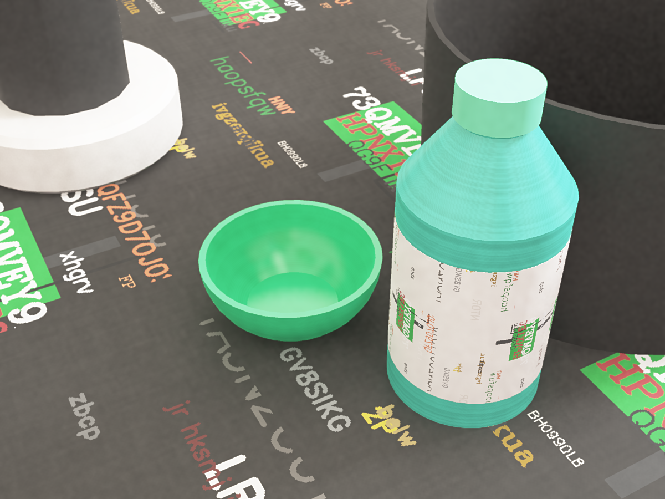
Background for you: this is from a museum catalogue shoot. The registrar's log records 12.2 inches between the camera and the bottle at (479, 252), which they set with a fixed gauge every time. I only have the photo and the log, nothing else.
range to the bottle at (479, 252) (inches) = 12.2
